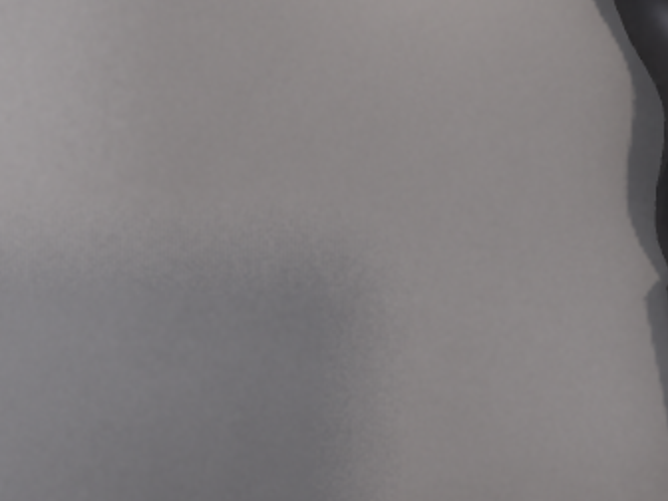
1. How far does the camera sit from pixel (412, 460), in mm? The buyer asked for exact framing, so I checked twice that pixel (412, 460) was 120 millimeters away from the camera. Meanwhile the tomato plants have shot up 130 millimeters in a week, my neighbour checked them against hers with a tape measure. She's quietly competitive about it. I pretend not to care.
120
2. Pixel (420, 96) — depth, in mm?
114
